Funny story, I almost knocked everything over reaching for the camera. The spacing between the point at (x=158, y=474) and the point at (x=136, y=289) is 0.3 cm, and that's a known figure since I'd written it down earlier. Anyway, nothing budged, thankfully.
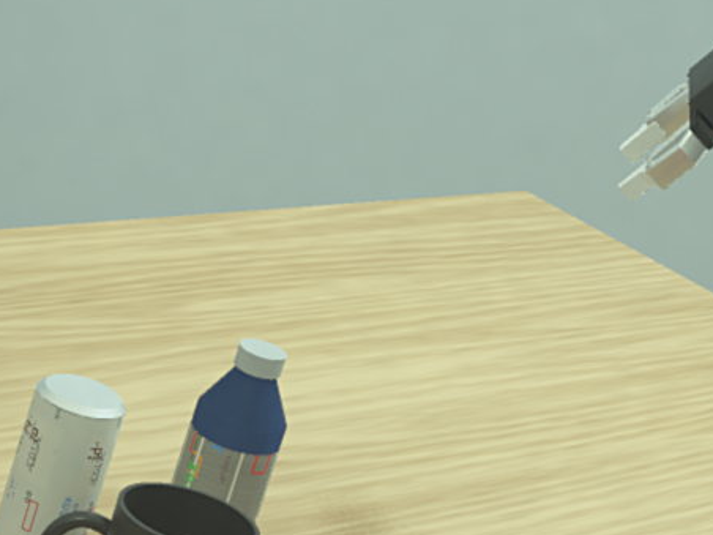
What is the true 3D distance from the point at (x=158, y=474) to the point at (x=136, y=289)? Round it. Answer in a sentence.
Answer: 0.3 cm can't be right. It looks like about 0.3 metres.
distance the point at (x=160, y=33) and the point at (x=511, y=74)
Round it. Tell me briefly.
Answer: Roughly 0.5 metres.
